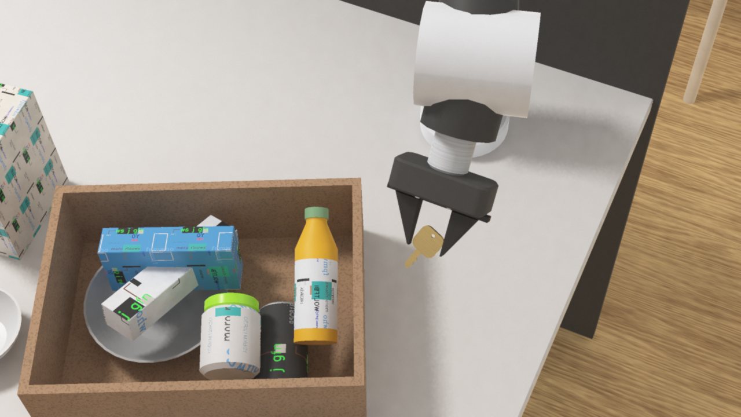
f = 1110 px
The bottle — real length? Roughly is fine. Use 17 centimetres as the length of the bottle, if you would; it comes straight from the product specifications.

17 centimetres, as you mentioned.

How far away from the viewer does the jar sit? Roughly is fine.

That's 131 centimetres.

